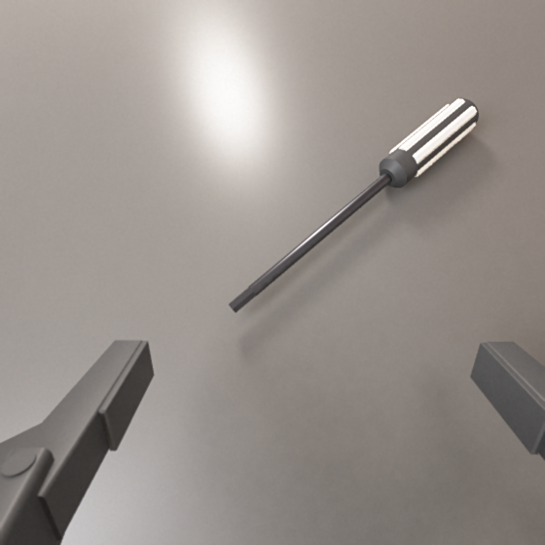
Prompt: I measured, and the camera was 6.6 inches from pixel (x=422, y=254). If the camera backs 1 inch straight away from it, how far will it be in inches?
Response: 7.6 inches.

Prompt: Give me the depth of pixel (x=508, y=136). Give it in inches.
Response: 7.6 inches.

